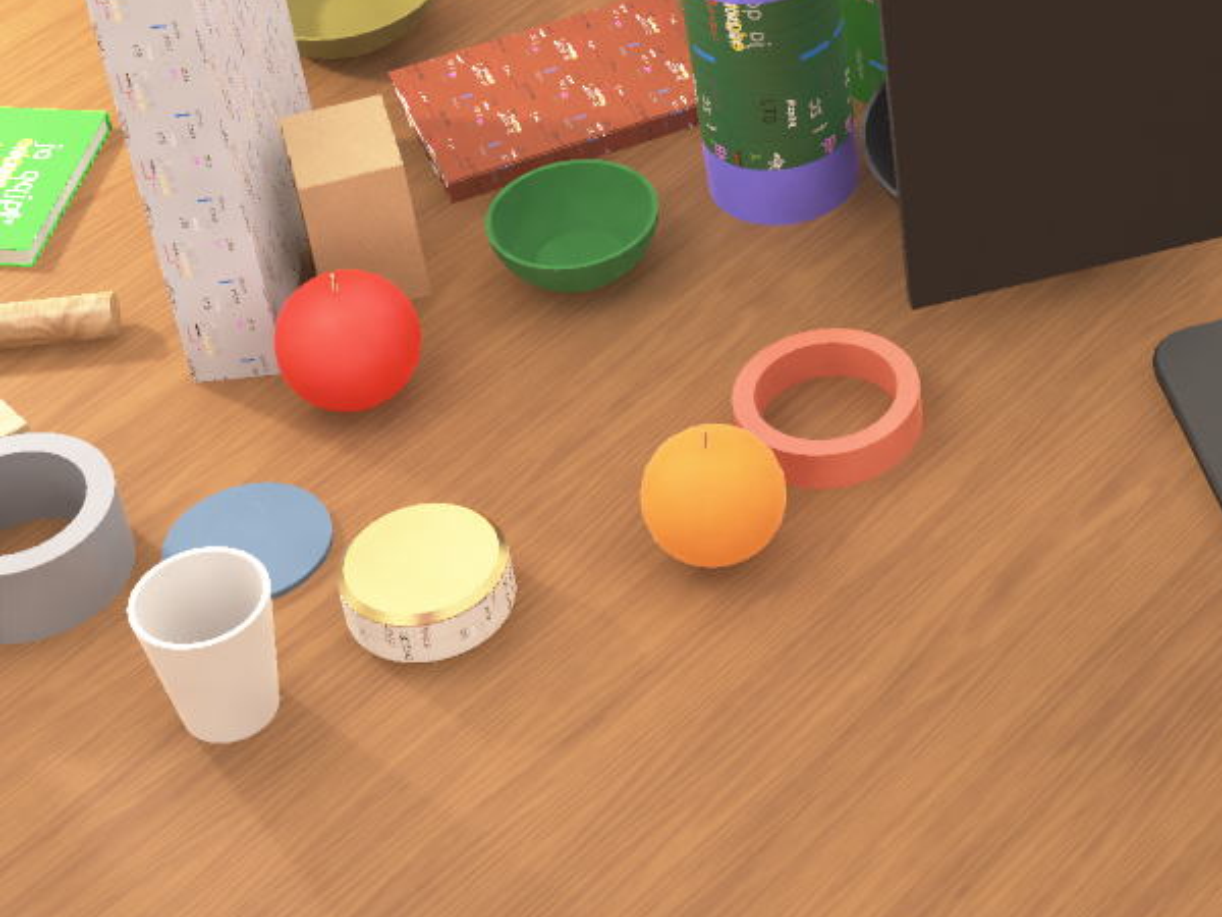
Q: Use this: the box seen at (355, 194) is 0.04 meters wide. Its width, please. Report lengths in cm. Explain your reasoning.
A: Actual size = 4.0 cm (from the question)
There's nothing to calculate: the width is 4.0 cm.
